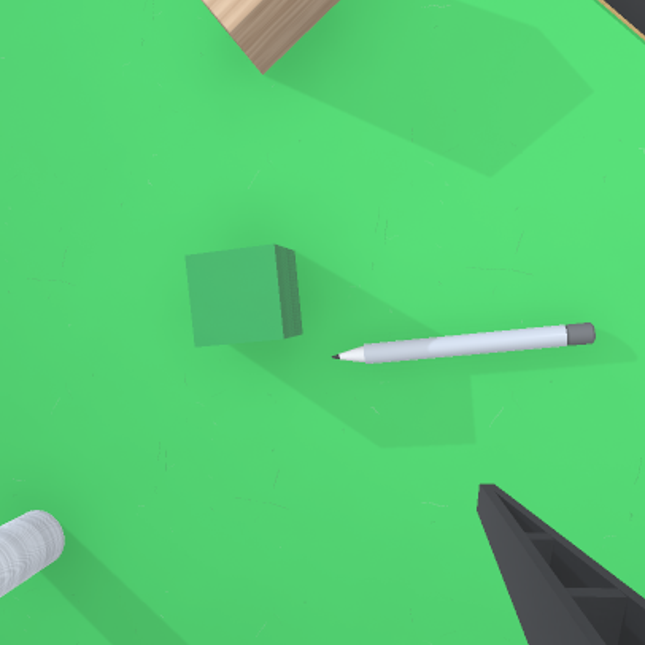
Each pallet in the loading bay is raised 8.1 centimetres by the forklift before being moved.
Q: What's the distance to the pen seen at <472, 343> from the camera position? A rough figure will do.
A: It's about 28 centimetres away.
